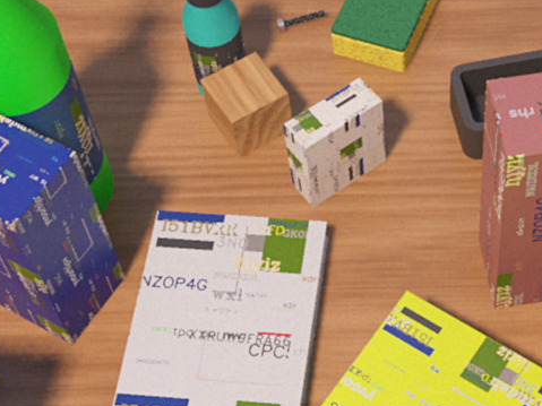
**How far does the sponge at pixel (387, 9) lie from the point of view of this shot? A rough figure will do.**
Around 43 in.

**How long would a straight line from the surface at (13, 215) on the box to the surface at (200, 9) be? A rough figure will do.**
Around 10 in.

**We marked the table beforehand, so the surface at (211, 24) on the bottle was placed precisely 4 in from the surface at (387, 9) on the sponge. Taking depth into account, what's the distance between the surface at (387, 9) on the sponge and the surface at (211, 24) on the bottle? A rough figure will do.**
4 in.

